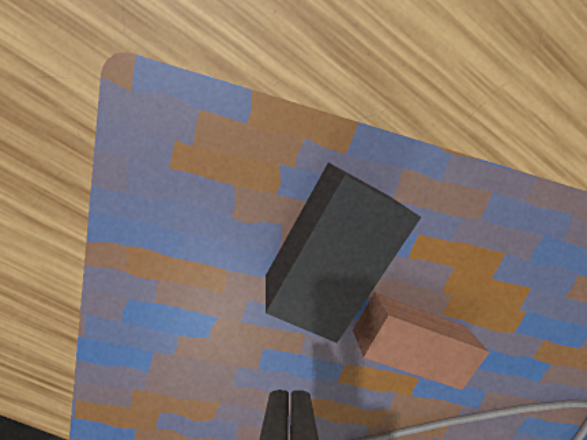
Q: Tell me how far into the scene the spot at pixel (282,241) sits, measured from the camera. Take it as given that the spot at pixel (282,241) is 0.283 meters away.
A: 0.283 meters
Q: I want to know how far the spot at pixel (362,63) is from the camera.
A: 0.251 meters
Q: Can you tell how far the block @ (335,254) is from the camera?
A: 0.225 meters
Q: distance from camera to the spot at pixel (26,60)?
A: 0.234 meters
